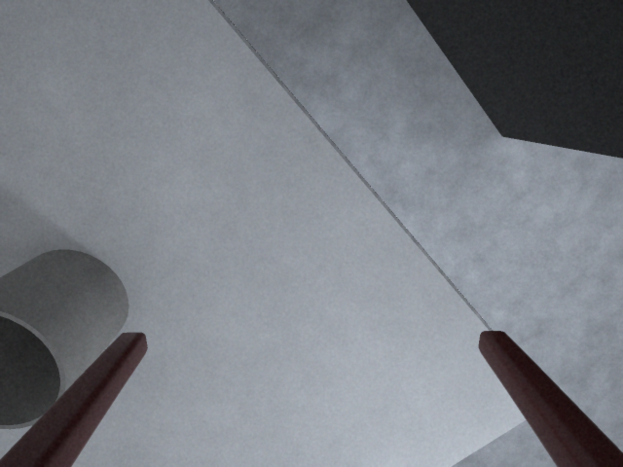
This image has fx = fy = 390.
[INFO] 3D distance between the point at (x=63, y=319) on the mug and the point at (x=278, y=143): 171 mm.
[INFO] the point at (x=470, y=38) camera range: 657 mm.
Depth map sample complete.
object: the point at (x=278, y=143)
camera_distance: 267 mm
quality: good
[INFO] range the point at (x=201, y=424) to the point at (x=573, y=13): 556 mm.
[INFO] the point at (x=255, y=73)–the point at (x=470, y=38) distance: 553 mm.
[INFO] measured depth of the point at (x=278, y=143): 267 mm.
